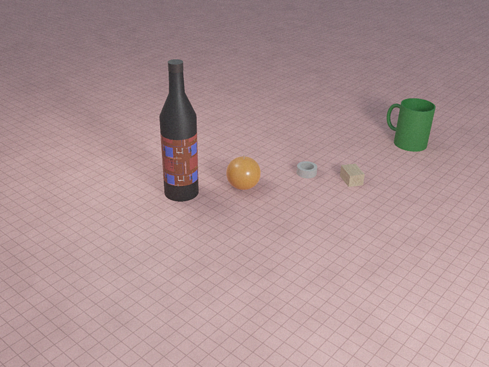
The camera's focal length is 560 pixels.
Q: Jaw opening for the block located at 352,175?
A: It's about 5.5cm across.
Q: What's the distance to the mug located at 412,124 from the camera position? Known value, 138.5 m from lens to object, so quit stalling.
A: I think there's been a mix-up: it looks like 138.5cm, not 138.5 m.
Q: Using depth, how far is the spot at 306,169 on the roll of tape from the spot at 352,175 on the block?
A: Estimated: 10.6cm.
